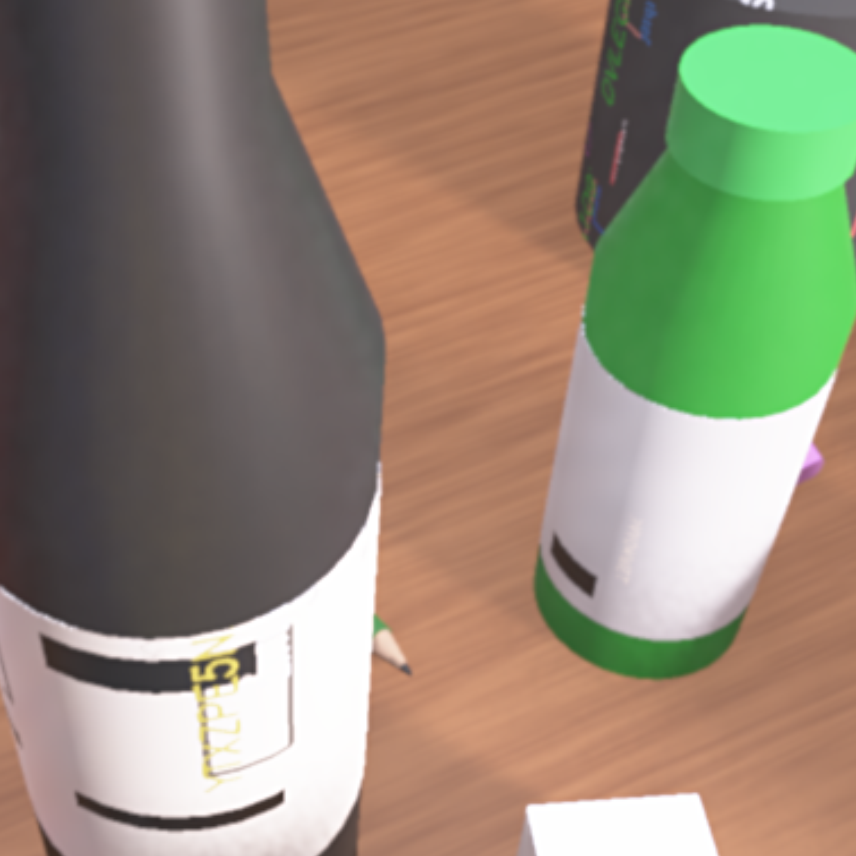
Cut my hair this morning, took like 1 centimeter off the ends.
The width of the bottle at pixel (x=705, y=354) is 4 centimeters.
